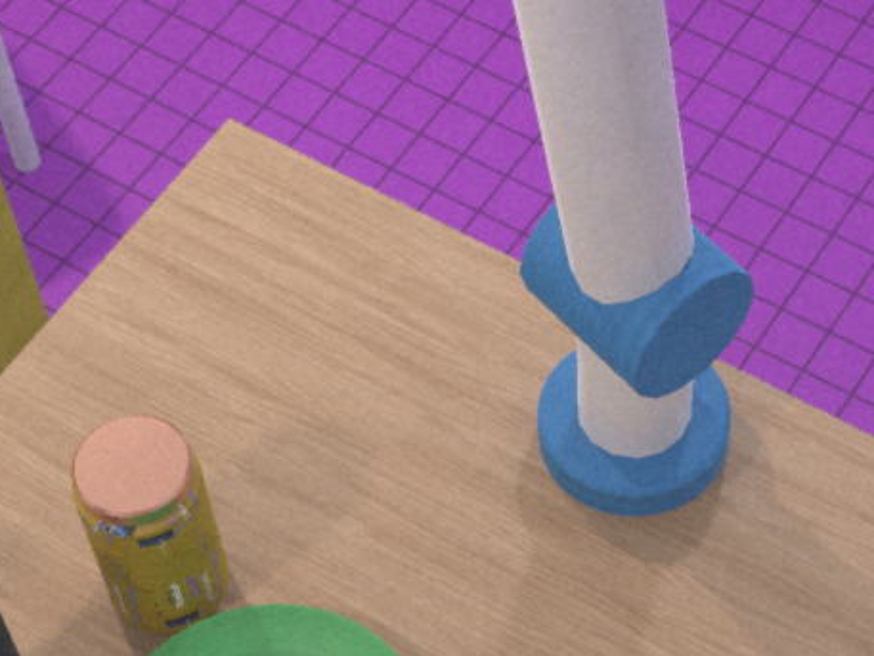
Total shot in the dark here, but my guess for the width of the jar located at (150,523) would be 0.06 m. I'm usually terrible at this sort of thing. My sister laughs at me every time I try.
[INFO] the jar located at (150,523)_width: 0.08 m
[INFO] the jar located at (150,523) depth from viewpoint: 1.43 m
